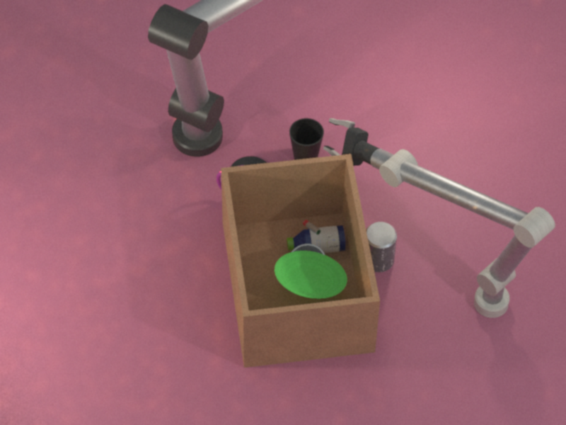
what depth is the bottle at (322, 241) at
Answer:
442cm
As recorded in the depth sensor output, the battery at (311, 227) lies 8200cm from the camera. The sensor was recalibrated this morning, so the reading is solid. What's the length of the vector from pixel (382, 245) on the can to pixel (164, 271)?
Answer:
51cm
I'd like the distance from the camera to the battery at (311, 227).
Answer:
8200cm can't be right. It looks like about 443cm.
